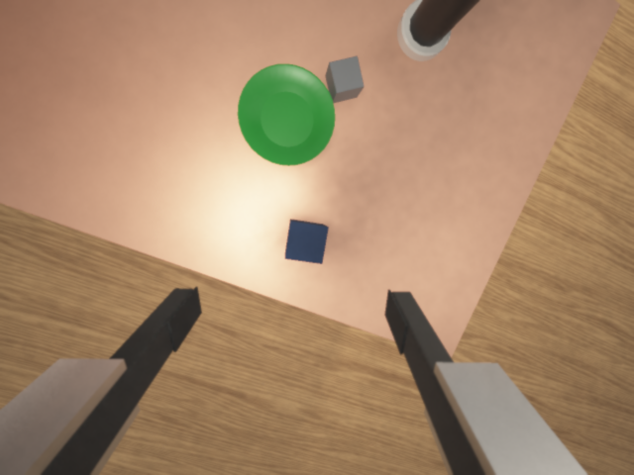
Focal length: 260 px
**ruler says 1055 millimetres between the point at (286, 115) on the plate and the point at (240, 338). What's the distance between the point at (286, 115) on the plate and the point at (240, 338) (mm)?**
1055 millimetres

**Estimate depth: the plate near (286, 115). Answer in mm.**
447 millimetres

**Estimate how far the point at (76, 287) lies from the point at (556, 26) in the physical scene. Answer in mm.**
1685 millimetres

